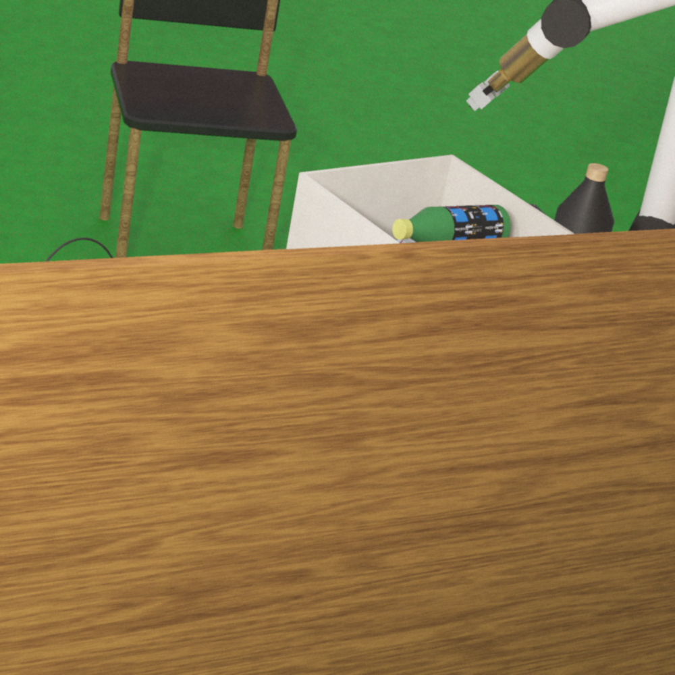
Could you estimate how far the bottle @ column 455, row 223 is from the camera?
2.43 metres.
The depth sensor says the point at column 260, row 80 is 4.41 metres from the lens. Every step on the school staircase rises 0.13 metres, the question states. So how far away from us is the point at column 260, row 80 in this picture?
4.41 metres.
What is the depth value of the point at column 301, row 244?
2.49 metres.
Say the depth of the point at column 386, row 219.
2.61 metres.
